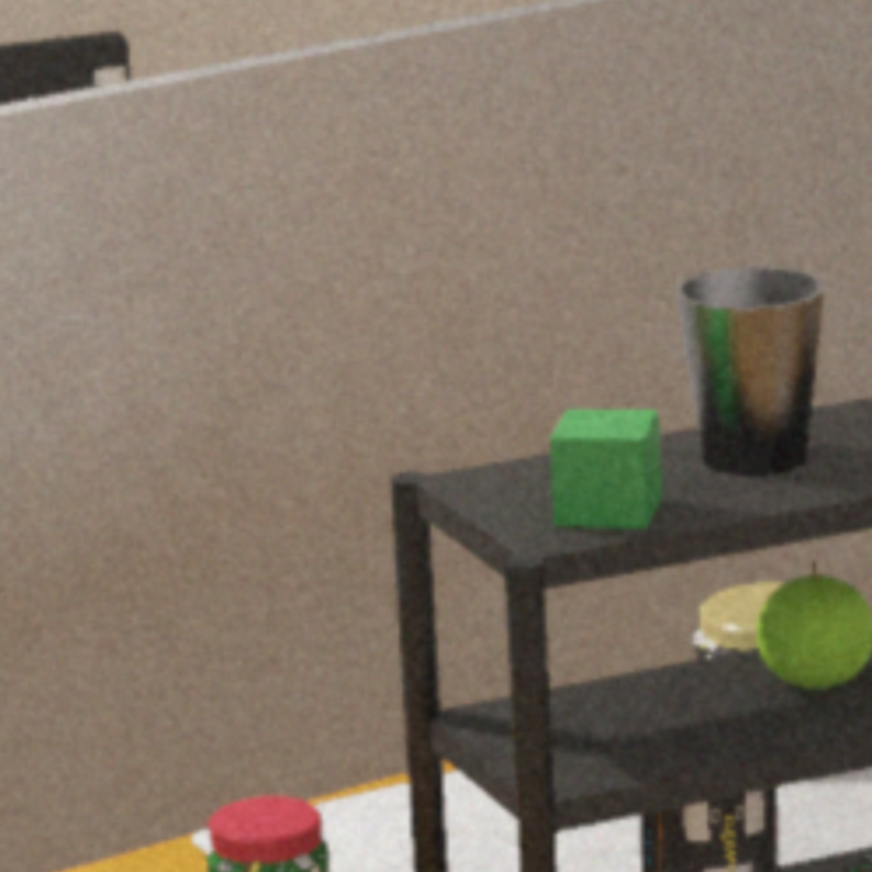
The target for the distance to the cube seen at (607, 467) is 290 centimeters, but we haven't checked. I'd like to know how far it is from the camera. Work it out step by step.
Physical size ~ 5.5 cm
Edge pixels: (551, 469), (660, 469)
Size in pixels = 660 - 551 = 109 px
Focal length ~ 4940 px
Depth = focal length * physical size / size in pixels = 4940 * 5.5 / 109 = 249.3 cm
